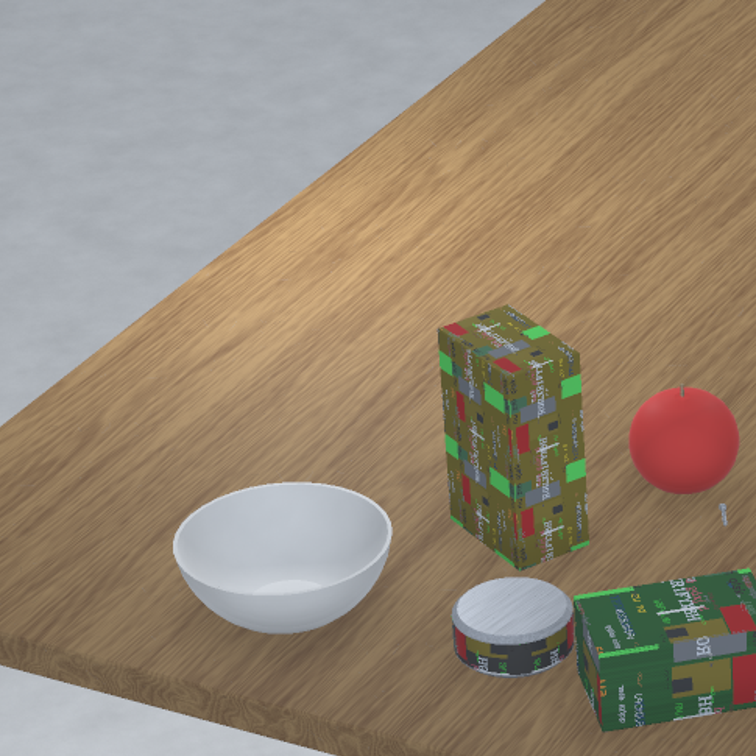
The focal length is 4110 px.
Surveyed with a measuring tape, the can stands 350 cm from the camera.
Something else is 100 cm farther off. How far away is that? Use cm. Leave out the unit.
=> 450
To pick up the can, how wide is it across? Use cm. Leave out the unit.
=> 10
